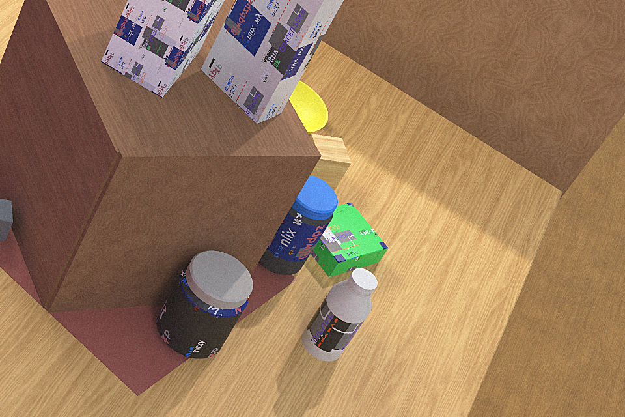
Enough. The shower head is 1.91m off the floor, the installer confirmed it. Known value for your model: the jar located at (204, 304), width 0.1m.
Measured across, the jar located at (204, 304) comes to 0.1m.
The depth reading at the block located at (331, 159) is 2.5m.
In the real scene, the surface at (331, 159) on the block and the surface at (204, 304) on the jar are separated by 0.51m, point to point.
